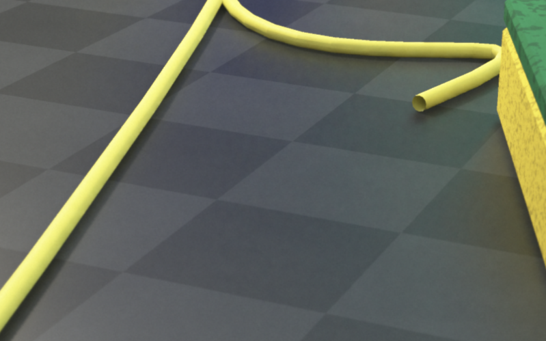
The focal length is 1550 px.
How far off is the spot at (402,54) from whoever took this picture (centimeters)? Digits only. 41.4
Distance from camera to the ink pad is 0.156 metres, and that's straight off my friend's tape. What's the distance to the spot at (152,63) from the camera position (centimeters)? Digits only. 40.6
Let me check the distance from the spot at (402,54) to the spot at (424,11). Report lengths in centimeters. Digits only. 5.1
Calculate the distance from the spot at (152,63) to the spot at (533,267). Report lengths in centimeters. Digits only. 15
